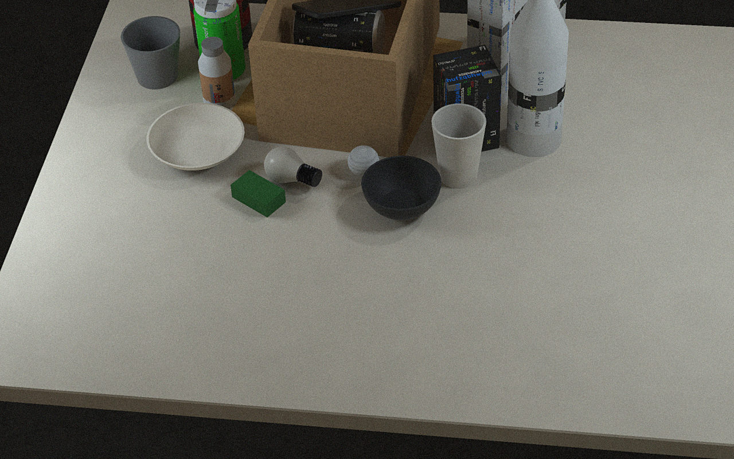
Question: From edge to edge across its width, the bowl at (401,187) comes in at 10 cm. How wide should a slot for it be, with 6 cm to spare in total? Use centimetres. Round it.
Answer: 16 cm

